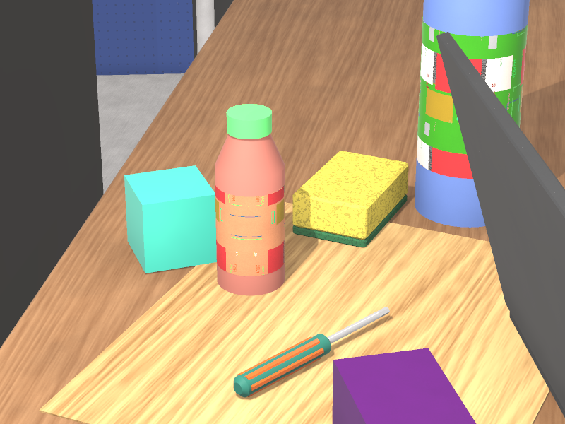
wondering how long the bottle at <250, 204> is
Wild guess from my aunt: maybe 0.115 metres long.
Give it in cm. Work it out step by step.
Depth ≈ 95.2 cm
Edge pixels: (249, 104), (249, 295)
Span in pixels = 295 - 104 = 191 px
Focal length ≈ 1420 px
Actual span = depth * span in pixels / focal length = 95.2 * 191 / 1420 = 12.8 cm
